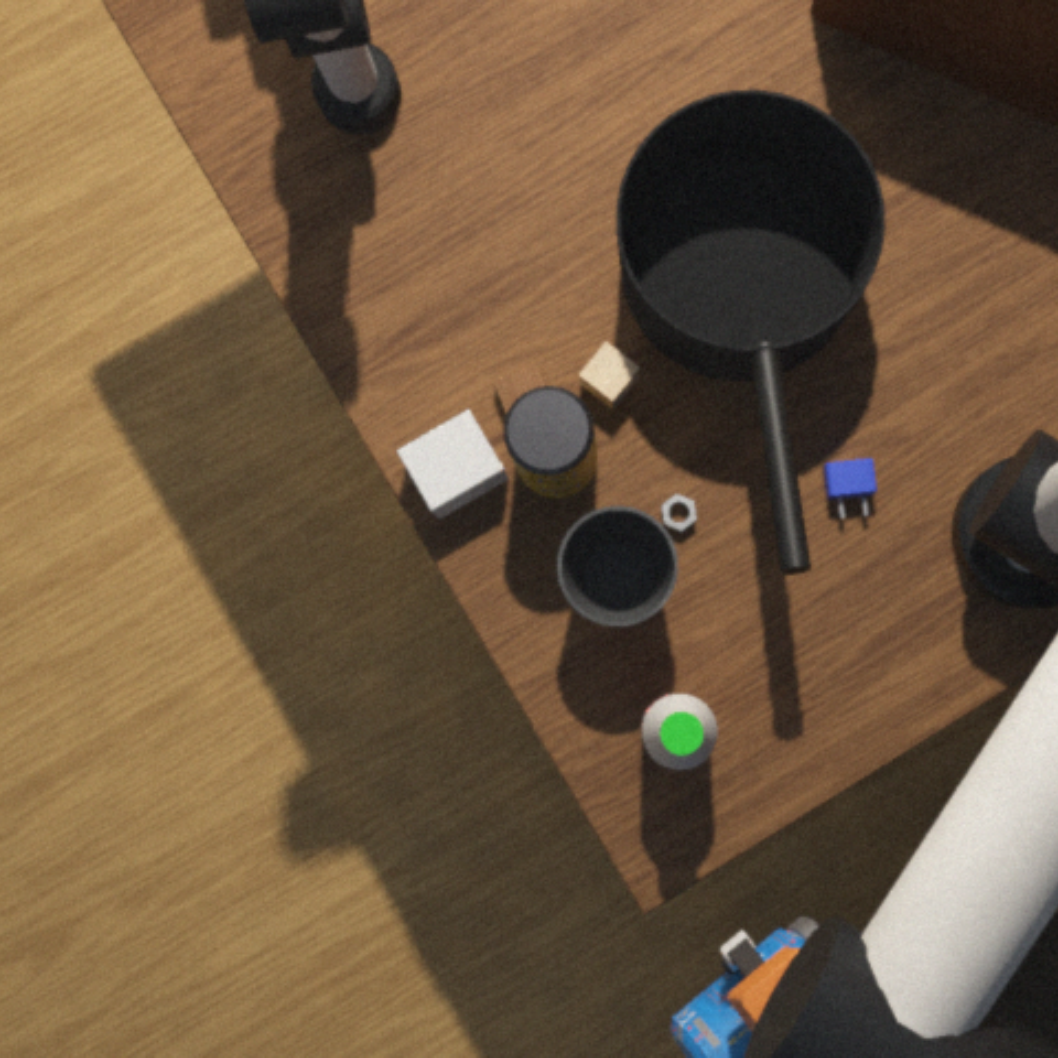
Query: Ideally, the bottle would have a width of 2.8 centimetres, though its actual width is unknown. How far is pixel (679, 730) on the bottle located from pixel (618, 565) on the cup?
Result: 18.5 centimetres
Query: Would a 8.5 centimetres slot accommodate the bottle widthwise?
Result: Yes
